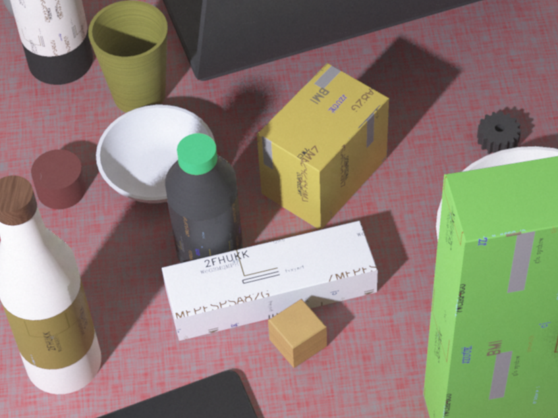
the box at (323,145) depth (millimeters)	1204
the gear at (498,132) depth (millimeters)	1292
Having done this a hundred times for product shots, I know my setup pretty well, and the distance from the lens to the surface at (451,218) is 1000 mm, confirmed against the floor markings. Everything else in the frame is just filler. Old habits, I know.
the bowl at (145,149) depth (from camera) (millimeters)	1412
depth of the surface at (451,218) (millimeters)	1000
